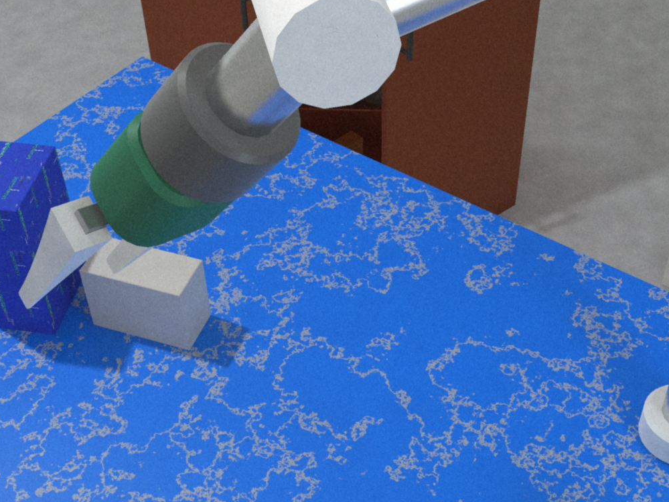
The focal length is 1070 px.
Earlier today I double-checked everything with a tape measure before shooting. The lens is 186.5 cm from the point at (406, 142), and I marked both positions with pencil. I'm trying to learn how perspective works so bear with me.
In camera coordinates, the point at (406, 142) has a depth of 186.5 cm.
